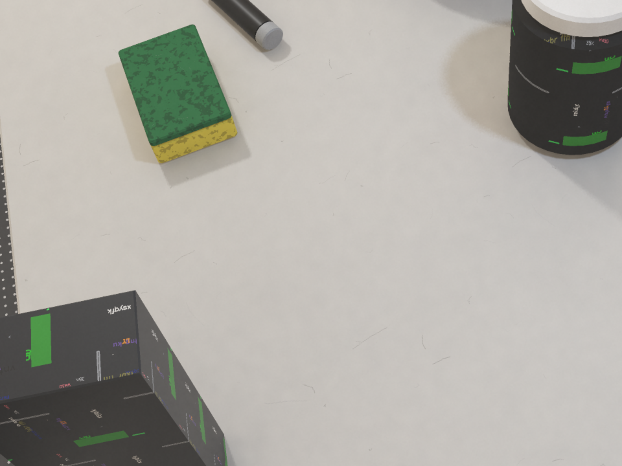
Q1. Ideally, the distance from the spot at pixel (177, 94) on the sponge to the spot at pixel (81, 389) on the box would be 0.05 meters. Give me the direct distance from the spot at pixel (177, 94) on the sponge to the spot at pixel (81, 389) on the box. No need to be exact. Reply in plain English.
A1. I get 0.31 meters.

